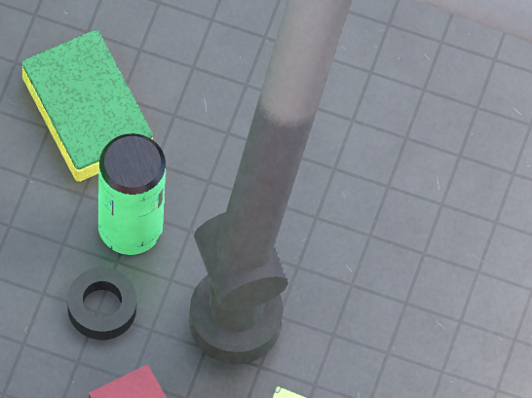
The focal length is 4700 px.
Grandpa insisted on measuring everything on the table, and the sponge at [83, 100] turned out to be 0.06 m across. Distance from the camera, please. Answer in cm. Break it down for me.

Actual size ≈ 6.0 cm (as stated)
Endpoints: (47, 123), (126, 83)
Apparent size = √((126 − 47)² + (123 − 83)²) = 89 px
Depth = focal length × actual size / apparent size = 4700 × 6.0 / 89 = 316.9 cm
